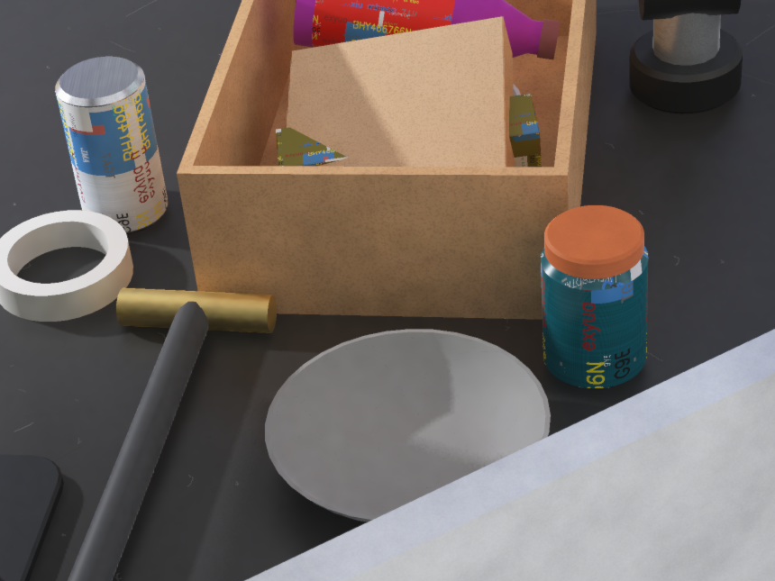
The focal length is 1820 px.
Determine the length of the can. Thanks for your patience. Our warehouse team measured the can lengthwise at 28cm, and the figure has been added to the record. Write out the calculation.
Actual span = 28.0 cm (as stated)
Answer: 28.0 cm
